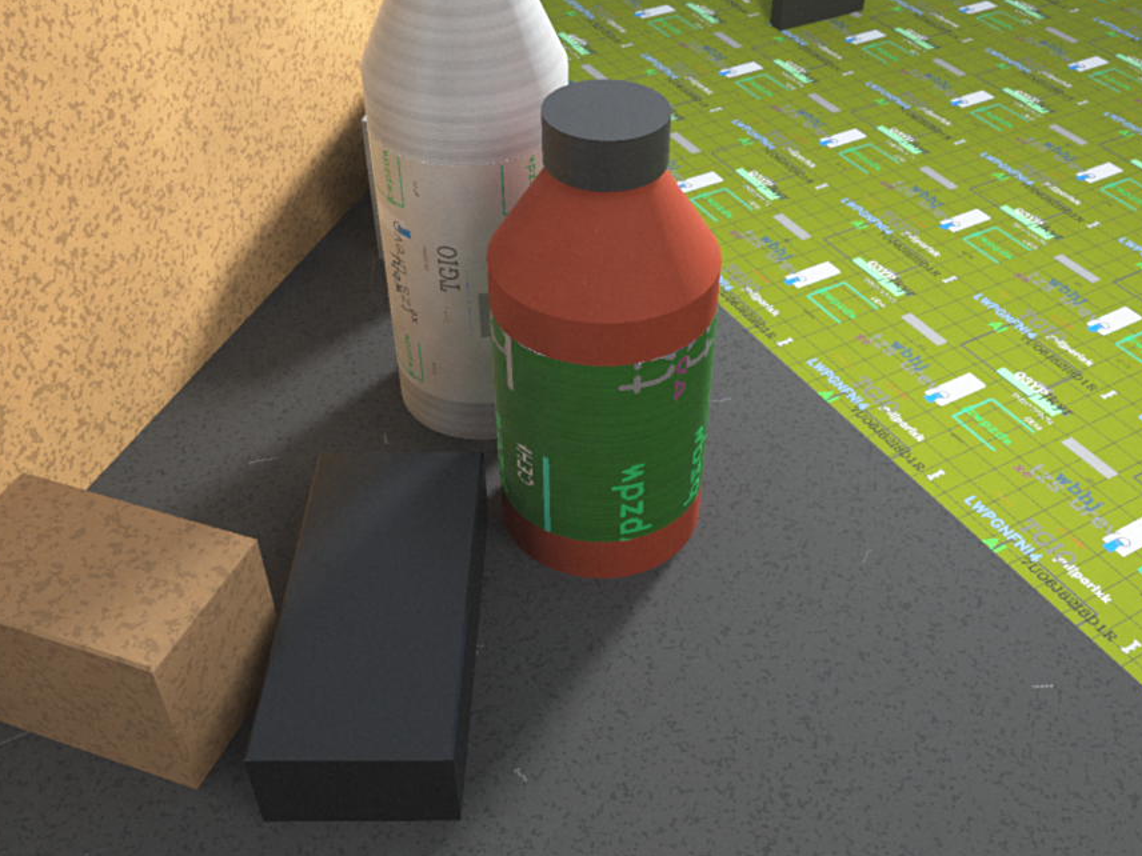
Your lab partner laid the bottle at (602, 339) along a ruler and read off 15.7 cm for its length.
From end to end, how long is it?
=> 15.7 cm
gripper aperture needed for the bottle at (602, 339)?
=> approx. 6.5 cm
